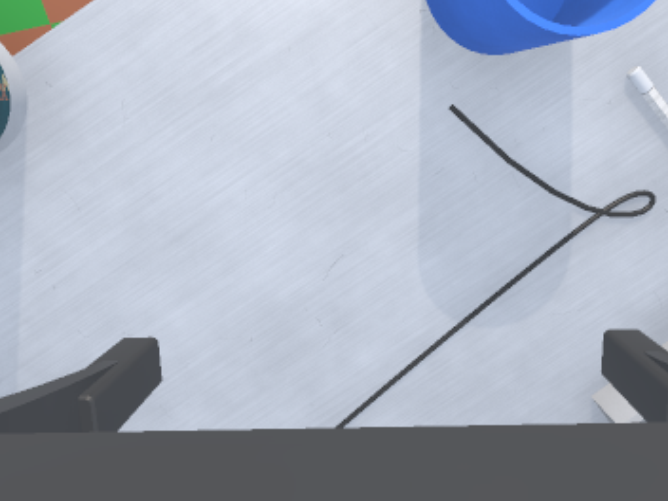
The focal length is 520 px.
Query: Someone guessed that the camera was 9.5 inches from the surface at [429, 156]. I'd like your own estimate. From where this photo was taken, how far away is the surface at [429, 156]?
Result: I'd estimate 11.1 inches.
